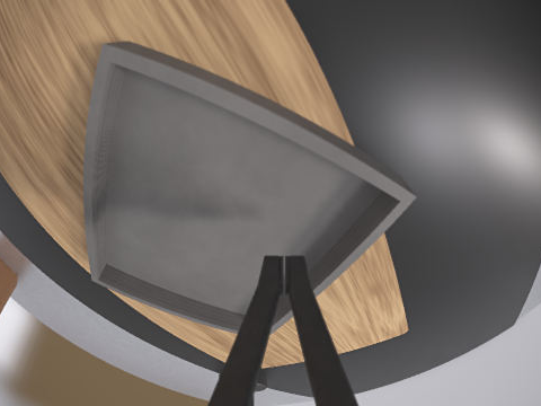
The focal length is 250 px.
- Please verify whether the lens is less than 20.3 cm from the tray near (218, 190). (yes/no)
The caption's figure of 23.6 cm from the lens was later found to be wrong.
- Yes.
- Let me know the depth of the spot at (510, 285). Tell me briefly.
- About 22.8 cm.
